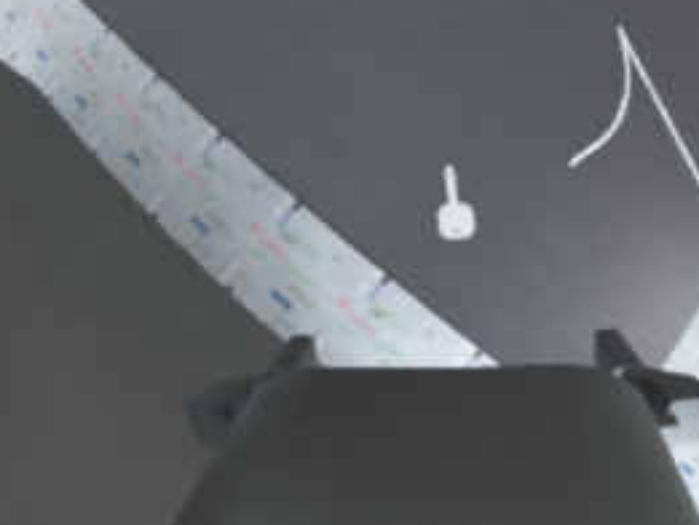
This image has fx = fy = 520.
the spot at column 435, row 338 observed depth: 133.1 centimeters.
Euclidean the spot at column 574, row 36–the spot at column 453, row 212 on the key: 21.2 centimeters.
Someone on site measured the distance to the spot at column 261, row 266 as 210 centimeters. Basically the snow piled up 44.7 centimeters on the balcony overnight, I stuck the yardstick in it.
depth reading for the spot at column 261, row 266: 210 centimeters.
